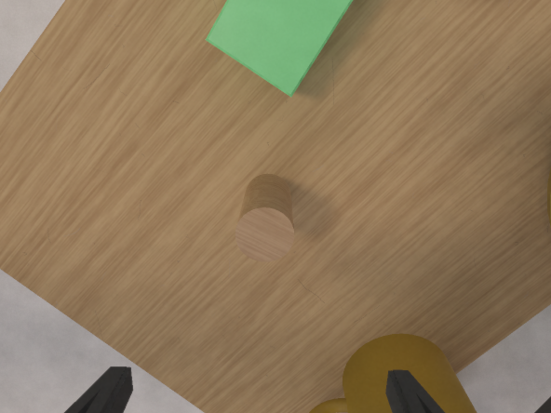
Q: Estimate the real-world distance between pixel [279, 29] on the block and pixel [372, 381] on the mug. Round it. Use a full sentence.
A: Taking depth into account, pixel [279, 29] on the block and pixel [372, 381] on the mug are 23cm apart.
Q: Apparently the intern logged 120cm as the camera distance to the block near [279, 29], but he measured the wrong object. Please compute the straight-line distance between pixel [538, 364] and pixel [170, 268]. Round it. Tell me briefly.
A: The Euclidean distance from pixel [538, 364] to pixel [170, 268] measures 30cm.
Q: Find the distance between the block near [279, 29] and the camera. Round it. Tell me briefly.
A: Measured from the camera, the block near [279, 29] is 21cm away.
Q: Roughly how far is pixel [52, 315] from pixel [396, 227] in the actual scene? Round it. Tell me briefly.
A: Between pixel [52, 315] and pixel [396, 227], the distance is 27cm.
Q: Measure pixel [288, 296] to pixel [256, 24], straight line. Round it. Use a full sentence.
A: The segment joining pixel [288, 296] and pixel [256, 24] has a length of 19cm.
